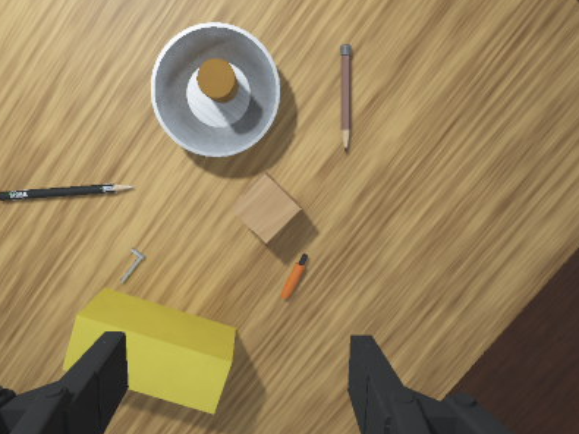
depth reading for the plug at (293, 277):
44.3 cm.
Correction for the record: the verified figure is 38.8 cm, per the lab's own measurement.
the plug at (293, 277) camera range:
38.8 cm.
